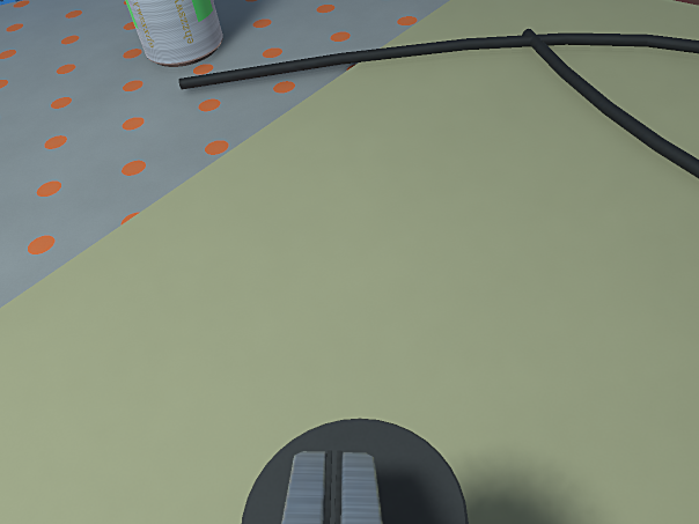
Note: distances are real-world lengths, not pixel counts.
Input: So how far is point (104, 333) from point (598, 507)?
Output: Roughly 19.5 centimetres in a straight line.
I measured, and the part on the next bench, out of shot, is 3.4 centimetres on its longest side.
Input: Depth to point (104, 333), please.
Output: It's roughly 27.3 centimetres from the lens.
